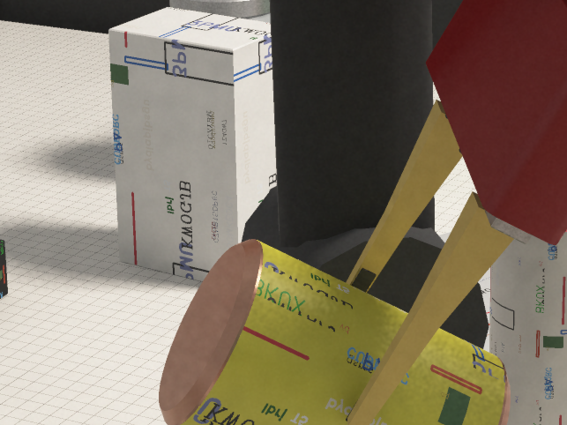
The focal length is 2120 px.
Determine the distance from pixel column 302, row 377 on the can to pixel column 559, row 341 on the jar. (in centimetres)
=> About 30.2 centimeters, straight-line.
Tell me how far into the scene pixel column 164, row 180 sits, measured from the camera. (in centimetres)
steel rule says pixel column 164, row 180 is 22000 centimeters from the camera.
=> That 22000 centimeters doesn't fit this picture. I'd estimate 128.2 centimeters.
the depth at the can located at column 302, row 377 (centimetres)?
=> About 73.6 centimeters.
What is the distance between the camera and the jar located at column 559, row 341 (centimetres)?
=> Somewhere near 101.2 centimeters.
